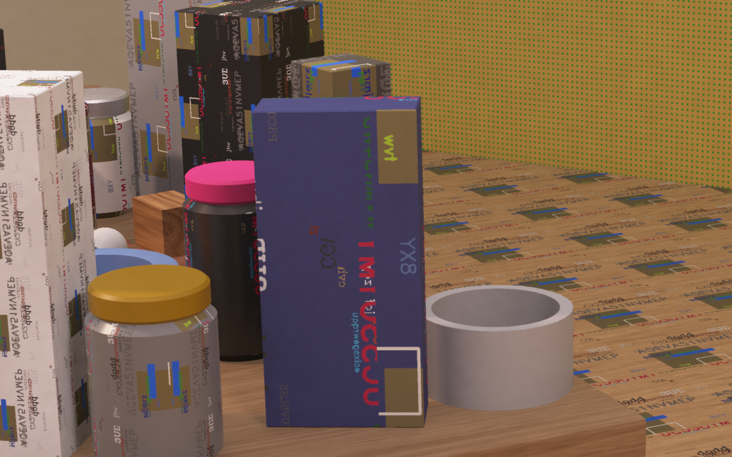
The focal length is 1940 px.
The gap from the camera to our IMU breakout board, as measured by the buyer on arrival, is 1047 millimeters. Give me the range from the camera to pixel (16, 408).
1050 millimeters
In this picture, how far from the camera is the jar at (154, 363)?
1011 millimeters
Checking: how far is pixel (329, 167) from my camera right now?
1056 millimeters
